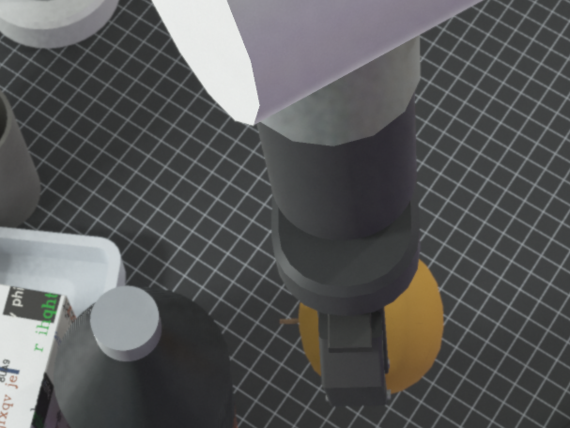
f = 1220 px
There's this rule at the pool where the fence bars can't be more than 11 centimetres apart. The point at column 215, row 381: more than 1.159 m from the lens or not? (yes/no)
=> No.
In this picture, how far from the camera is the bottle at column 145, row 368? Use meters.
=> 0.554 m.
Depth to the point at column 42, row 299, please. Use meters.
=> 0.678 m.
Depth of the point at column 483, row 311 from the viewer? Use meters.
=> 0.868 m.
